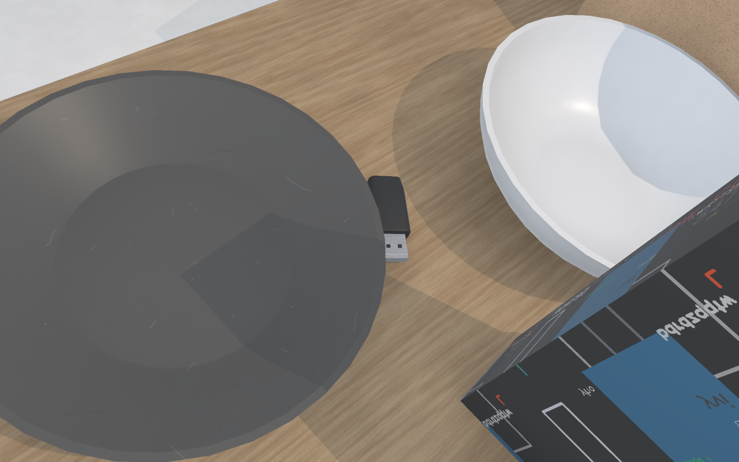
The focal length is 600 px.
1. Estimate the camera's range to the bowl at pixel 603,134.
I'd say 33.4cm.
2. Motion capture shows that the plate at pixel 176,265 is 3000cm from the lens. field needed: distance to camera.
Roughly 23.9cm. The 3000cm figure must have the wrong number or unit.
